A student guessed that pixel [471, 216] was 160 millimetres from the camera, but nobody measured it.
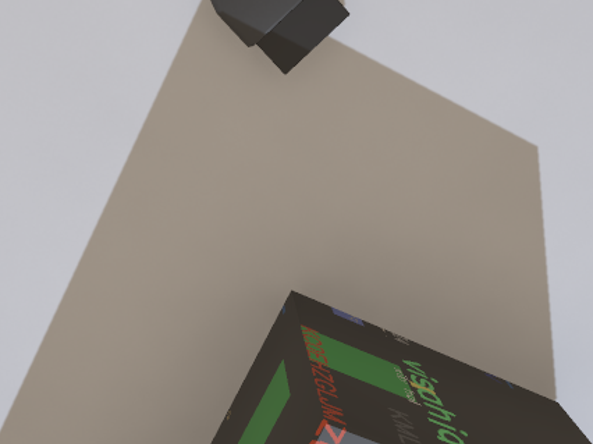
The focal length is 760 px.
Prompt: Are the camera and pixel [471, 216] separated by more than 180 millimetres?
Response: Yes

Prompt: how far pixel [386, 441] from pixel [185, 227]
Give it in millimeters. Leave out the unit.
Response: 84

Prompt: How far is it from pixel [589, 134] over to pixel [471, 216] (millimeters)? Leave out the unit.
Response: 42

